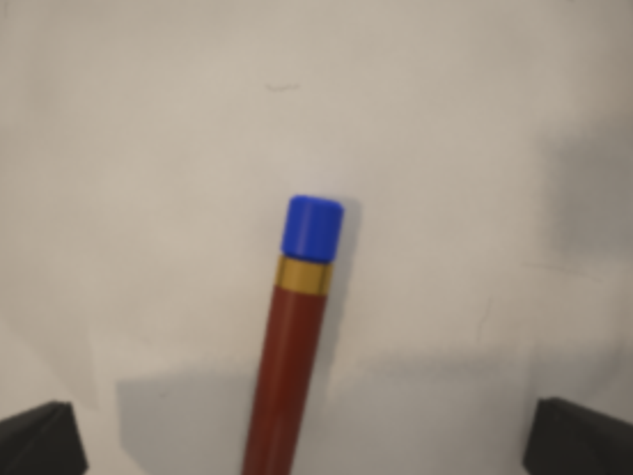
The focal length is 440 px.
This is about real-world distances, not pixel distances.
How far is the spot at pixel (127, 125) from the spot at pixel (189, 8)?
1.1 inches
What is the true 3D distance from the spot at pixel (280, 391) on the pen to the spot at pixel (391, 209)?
1.5 inches
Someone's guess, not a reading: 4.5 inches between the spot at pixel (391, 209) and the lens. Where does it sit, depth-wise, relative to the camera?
3.1 inches
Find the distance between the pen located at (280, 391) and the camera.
2.8 inches
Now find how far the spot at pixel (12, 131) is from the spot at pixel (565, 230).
4.9 inches
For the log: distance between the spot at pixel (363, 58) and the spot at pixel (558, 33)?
1.7 inches
